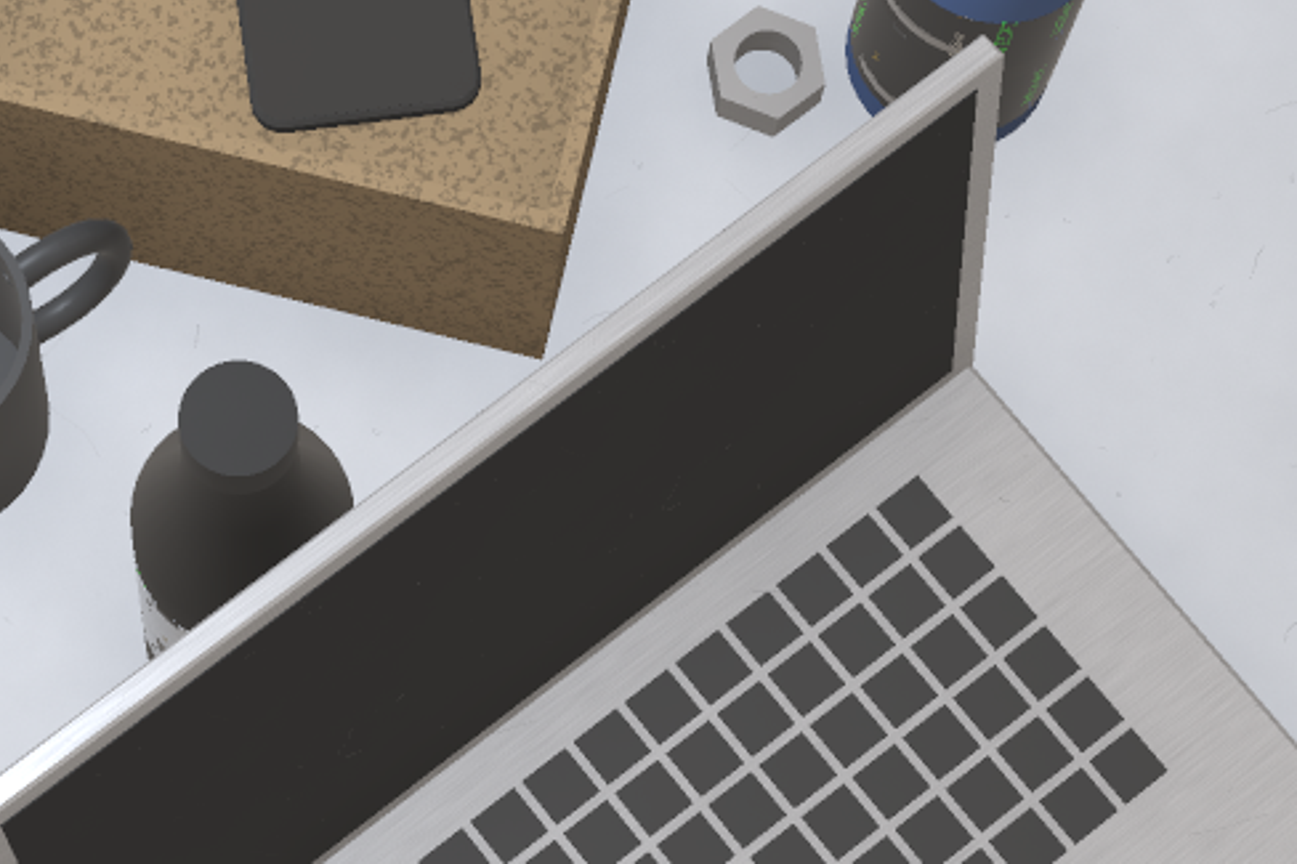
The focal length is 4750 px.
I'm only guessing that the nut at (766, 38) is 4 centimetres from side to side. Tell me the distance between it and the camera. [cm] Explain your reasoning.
Real span ≈ 3.6 cm
Endpoints: (710, 50), (822, 92)
Apparent span = √((822 - 710)² + (92 - 50)²) = 120 px
Depth = focal length · real span / apparent span = 4750 · 3.6 / 120 = 142.5 cm
